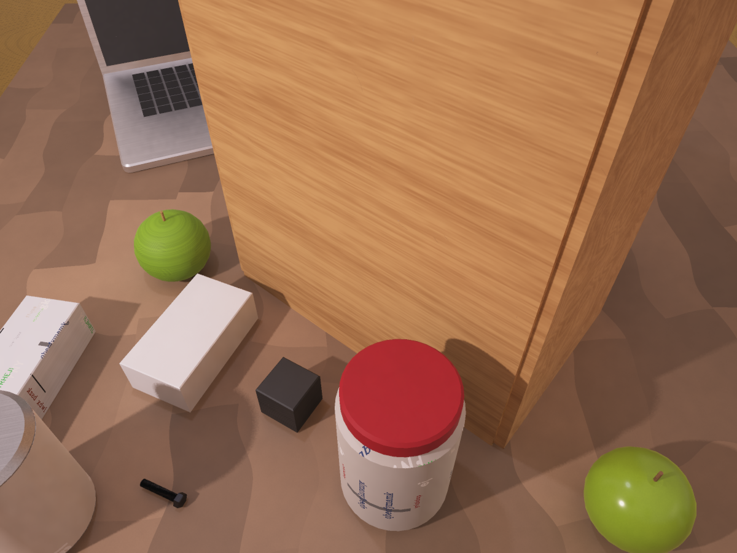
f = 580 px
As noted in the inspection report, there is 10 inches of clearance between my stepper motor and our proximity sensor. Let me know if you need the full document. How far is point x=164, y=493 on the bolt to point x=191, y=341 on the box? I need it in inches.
about 4.5 inches
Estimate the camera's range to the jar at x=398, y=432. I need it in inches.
about 12.3 inches
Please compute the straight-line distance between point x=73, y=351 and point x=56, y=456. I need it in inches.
about 5.8 inches
